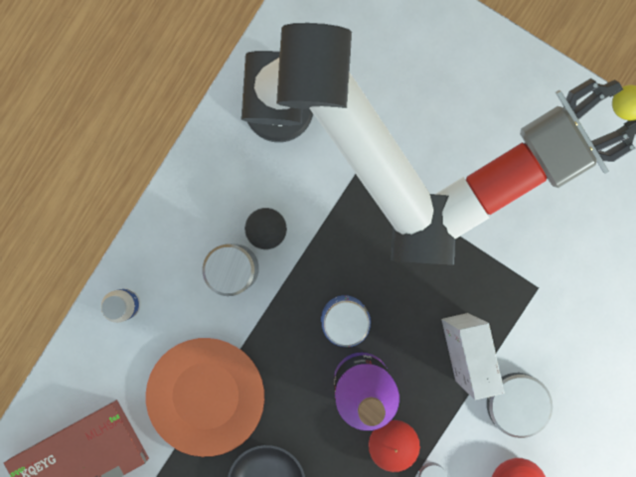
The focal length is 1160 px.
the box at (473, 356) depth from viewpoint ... 1.4 meters
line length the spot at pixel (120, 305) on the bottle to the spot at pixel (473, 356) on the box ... 0.5 meters
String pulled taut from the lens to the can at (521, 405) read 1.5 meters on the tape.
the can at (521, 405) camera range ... 1.5 meters
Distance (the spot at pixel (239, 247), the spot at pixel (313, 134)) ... 0.2 meters
